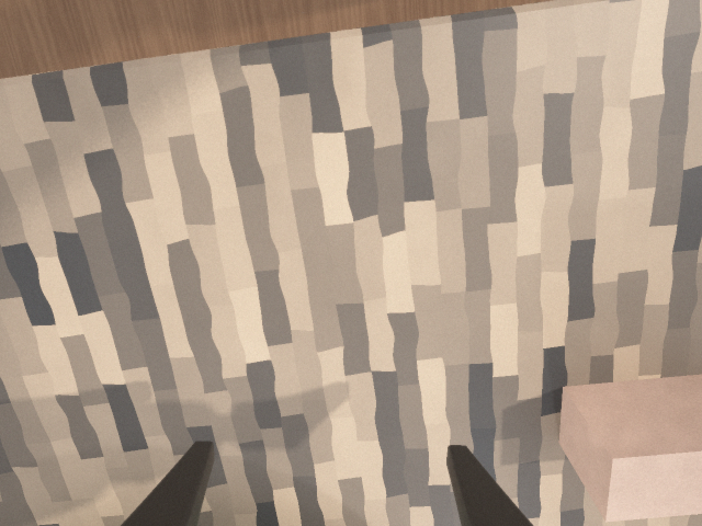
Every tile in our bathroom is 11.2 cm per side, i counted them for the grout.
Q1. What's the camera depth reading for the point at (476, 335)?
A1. That's 21.7 cm.

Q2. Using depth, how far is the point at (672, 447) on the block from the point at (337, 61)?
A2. roughly 16.5 cm

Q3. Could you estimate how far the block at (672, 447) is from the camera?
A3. About 19.3 cm from the camera.

